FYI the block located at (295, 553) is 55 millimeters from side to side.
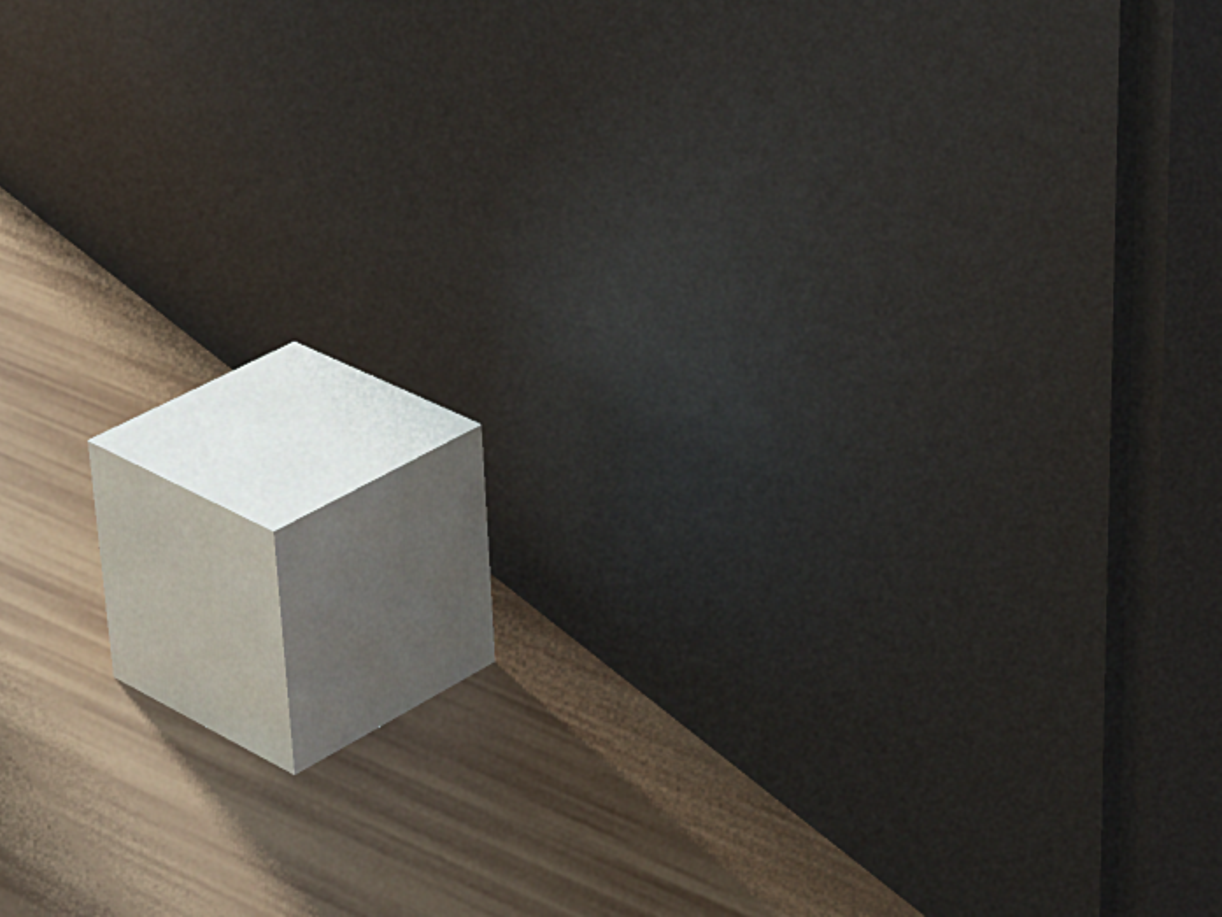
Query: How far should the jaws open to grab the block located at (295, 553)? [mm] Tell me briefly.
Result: The block located at (295, 553) measures 55 millimeters across.
